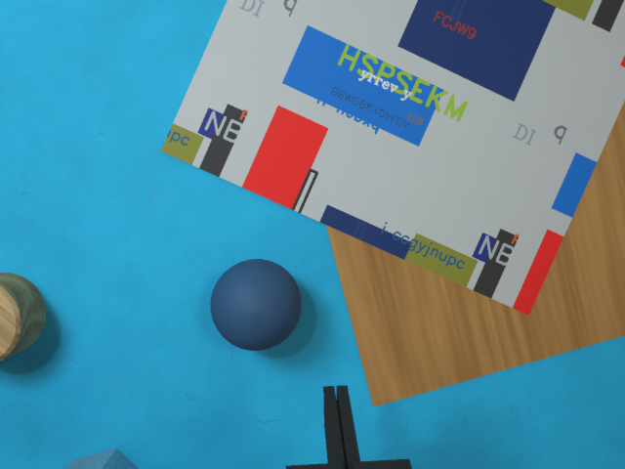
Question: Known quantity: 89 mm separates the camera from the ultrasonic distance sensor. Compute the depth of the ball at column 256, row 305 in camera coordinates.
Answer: roughly 208 mm

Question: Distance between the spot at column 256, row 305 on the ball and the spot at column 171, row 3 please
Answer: roughly 158 mm

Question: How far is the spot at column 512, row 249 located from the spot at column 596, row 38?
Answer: roughly 120 mm

